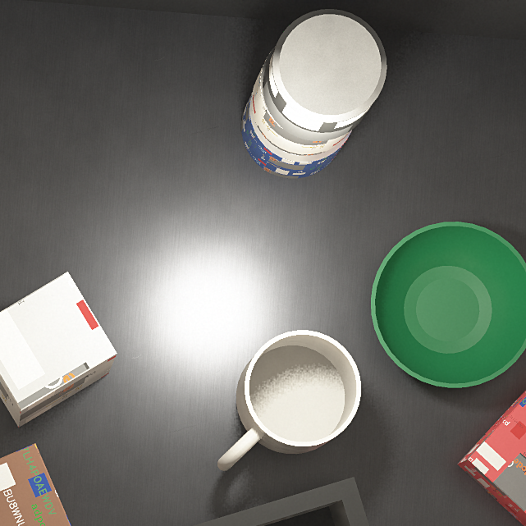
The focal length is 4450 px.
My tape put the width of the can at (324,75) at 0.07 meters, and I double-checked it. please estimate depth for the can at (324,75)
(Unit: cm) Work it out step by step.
Actual span = 7.0 cm, as given
Endpoints: (274, 50), (374, 100)
Span in the image = √((374 - 274)² + (100 - 50)²) = 112 px
Depth = focal length · actual span / span in the image = 4450 · 7.0 / 112 = 278.1 cm
